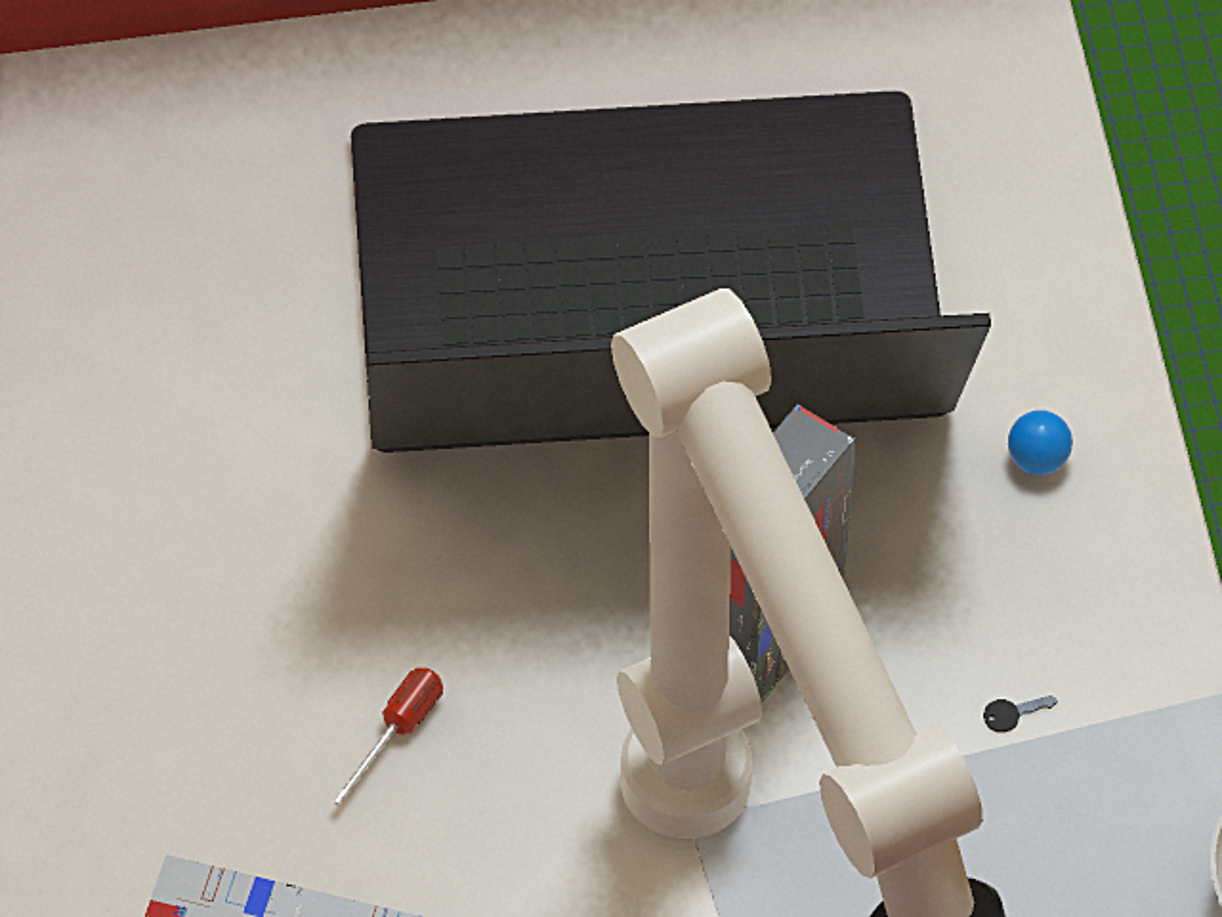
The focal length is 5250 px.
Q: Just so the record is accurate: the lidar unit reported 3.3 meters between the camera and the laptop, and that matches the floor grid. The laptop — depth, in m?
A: 3.3
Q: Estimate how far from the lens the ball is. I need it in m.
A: 3.2
